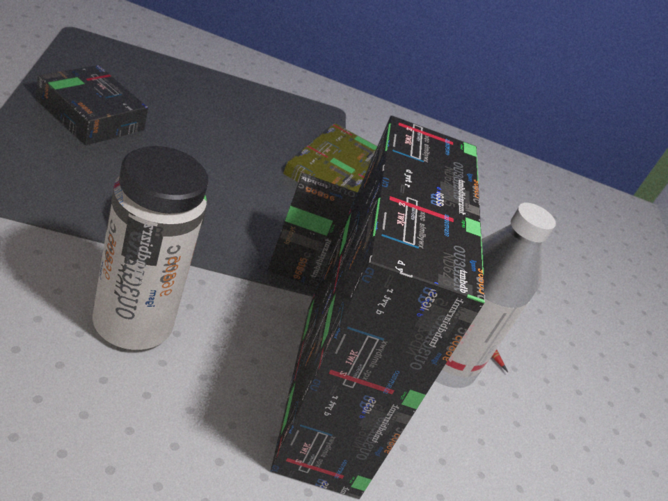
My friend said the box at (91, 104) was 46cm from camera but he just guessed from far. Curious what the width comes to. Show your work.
Distance from the camera: about 72.9 cm
Endpoints: (58, 72), (125, 134)
Span in the image = sqrt((125 - 58)^2 + (134 - 72)^2) = 91 px
Focal length: about 730 px
Actual span = distance from the camera * span in the image / focal length = 72.9 * 91 / 730 = 9.1 cm
